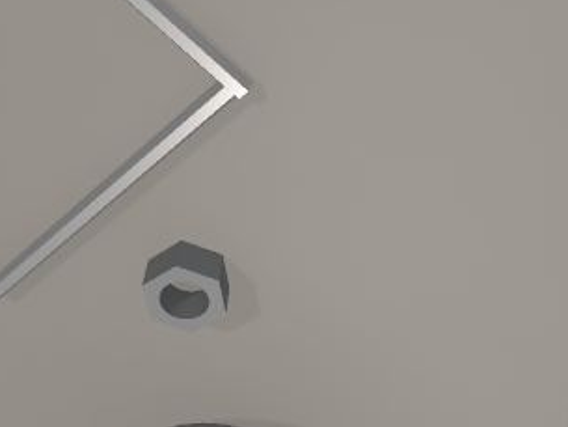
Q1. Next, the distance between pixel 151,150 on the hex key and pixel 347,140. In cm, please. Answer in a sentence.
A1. They're about 3.8 cm apart.

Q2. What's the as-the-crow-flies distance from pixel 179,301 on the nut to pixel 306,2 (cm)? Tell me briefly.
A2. ~7.3 cm

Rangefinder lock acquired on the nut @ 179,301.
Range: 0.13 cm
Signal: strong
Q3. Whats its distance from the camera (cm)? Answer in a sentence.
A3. I think there's been a mix-up: it looks like 19.4 cm, not 0.13 cm.

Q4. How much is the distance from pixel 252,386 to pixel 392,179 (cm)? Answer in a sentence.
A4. The distance is about 6.6 cm.

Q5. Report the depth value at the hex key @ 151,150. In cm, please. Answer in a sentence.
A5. I'd estimate 17.1 cm.

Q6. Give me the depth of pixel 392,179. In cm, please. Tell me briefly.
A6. Estimated at 17.8 cm.

